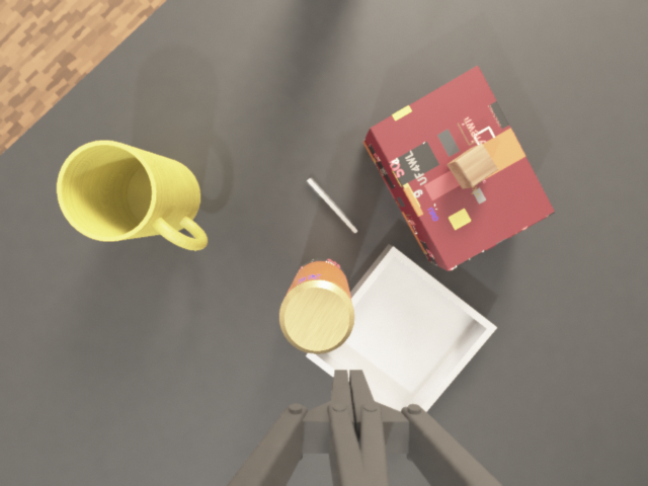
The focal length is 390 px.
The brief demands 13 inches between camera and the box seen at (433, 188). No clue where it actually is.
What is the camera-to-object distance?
12.8 inches
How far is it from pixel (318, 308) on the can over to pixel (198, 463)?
11 inches
